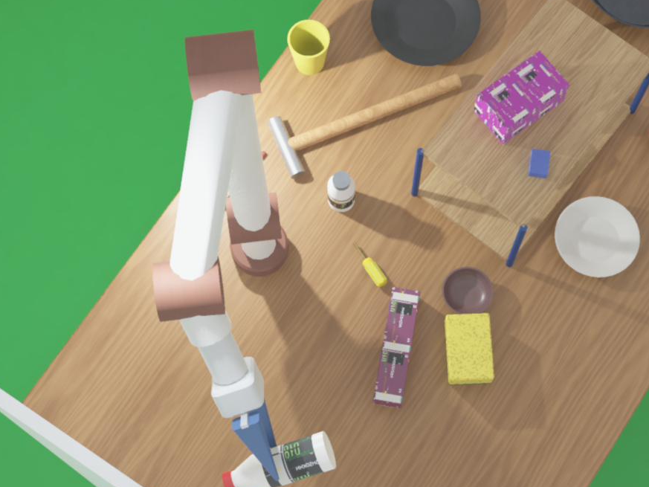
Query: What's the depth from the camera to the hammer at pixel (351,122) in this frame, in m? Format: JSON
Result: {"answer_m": 2.36}
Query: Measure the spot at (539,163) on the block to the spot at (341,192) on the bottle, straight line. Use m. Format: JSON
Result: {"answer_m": 0.34}
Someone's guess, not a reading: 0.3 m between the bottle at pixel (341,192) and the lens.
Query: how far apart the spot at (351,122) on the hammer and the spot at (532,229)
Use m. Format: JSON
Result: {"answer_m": 0.36}
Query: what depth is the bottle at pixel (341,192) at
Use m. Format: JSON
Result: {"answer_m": 2.26}
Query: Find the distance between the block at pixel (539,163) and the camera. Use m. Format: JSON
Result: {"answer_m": 2.13}
